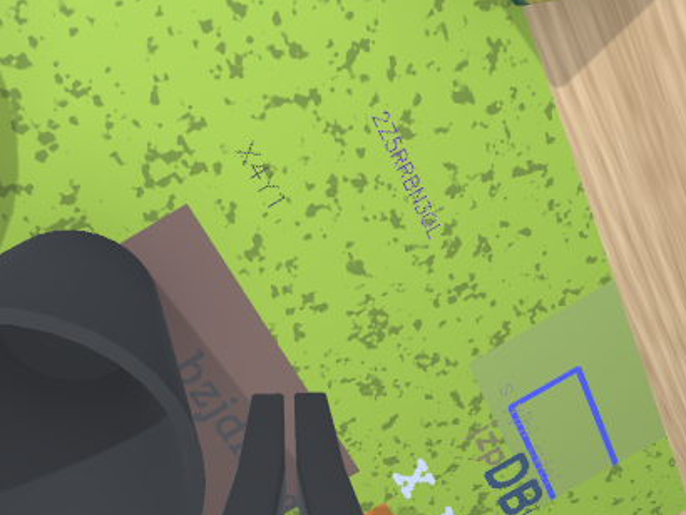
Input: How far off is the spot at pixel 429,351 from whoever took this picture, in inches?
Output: 8.8 inches
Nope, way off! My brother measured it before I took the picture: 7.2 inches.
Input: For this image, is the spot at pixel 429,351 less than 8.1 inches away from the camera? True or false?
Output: True
